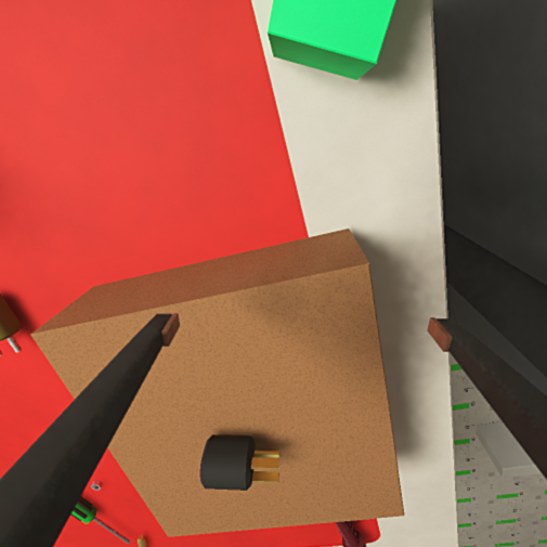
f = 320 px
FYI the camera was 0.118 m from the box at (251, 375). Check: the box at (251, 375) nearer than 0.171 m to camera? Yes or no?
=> Yes
